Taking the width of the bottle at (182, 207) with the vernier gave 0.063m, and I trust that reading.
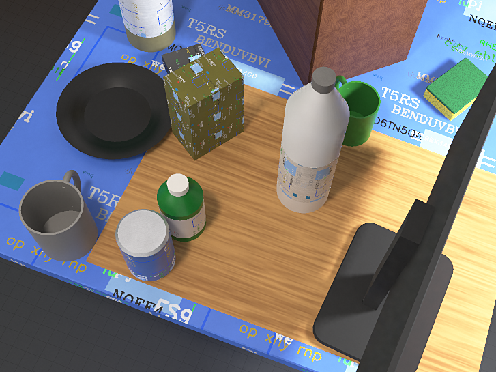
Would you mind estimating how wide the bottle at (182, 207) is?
0.063m
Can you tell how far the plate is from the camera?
1.105m
